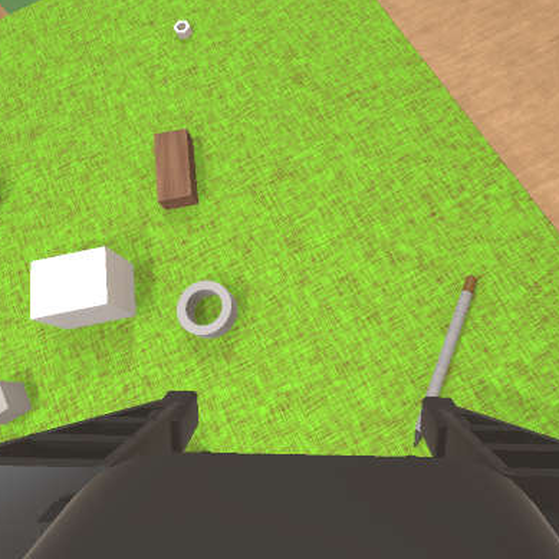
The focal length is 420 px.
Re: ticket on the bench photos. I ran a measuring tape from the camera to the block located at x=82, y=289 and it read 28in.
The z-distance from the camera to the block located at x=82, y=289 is 28in.
